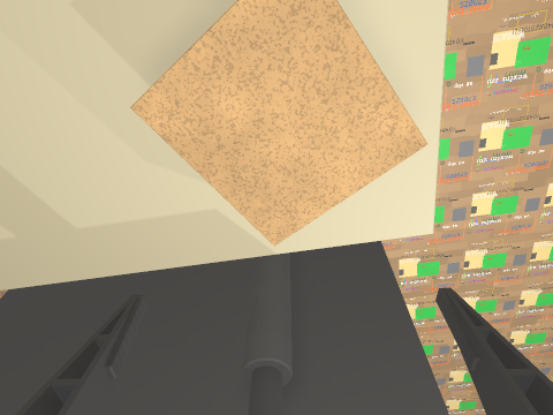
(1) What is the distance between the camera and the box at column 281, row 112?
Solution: Around 31 centimetres.
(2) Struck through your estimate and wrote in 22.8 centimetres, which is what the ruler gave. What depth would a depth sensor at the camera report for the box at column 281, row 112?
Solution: 22.8 centimetres.
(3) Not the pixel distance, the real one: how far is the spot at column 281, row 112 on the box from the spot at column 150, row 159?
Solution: Around 14.6 centimetres.
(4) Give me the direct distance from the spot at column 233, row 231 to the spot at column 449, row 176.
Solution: Around 67.9 centimetres.
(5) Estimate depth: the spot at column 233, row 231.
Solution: Around 35.3 centimetres.
